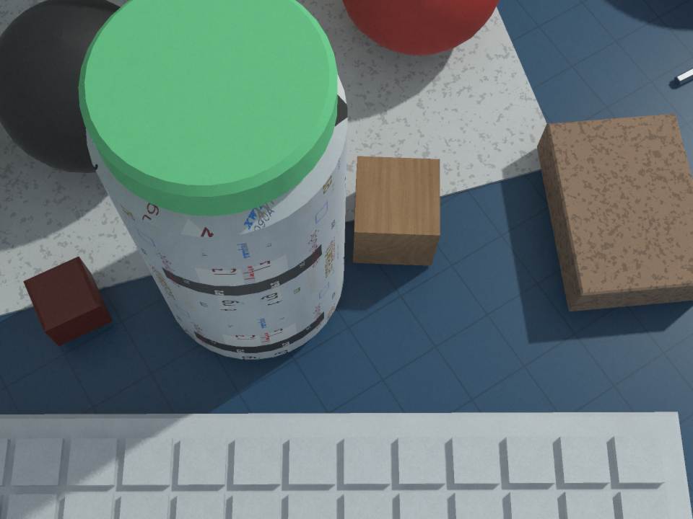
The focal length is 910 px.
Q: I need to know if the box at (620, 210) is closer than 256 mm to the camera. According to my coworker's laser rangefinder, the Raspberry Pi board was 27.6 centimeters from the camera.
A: no
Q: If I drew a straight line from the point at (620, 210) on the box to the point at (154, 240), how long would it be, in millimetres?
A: 187
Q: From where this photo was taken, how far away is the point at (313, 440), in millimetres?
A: 319
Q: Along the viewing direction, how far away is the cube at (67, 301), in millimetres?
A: 330
